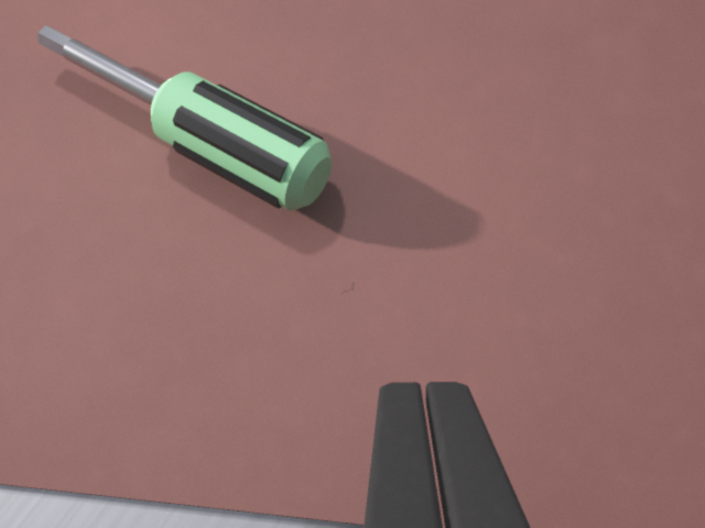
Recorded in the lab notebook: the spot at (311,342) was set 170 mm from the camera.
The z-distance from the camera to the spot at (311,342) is 170 mm.
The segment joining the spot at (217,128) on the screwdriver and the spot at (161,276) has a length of 41 mm.
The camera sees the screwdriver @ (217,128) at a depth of 174 mm.
